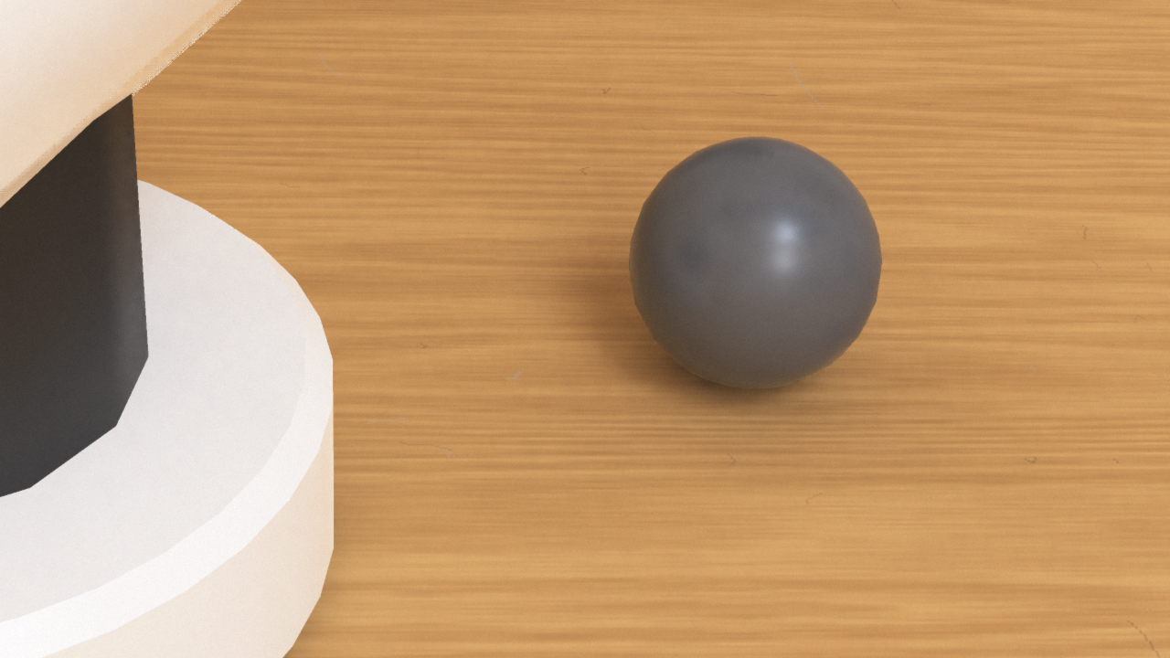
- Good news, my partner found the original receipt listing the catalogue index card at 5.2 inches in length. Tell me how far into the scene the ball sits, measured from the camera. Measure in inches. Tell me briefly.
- The camera sees the ball at a depth of 14.4 inches.
